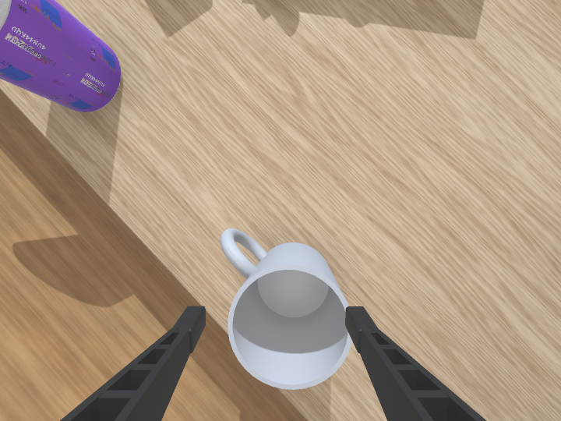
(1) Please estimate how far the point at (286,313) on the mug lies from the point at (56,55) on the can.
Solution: approx. 282 mm
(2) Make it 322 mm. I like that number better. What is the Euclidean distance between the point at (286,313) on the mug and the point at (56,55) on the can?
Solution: approx. 282 mm
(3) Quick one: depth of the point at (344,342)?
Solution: approx. 160 mm
